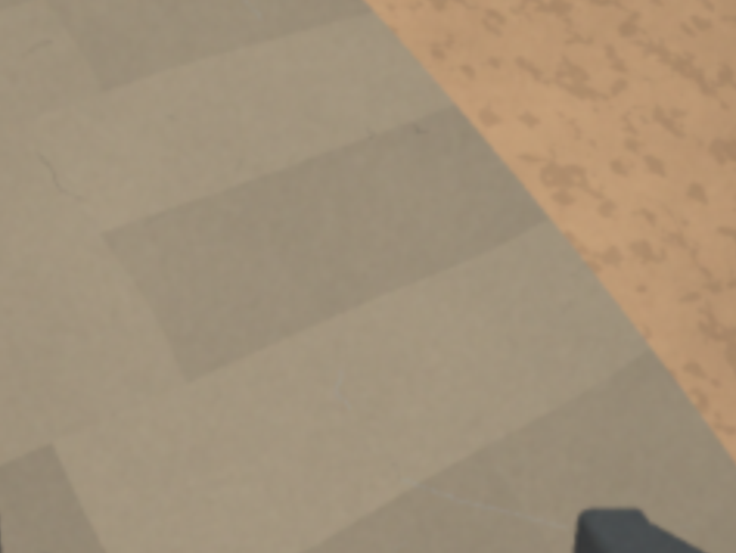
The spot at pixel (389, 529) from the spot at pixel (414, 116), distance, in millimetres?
149
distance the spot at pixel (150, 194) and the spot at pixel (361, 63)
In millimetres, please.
96
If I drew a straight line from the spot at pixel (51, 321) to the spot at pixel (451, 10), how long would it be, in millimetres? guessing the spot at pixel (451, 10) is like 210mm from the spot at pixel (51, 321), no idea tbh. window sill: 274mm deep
200
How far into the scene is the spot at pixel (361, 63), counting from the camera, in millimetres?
352
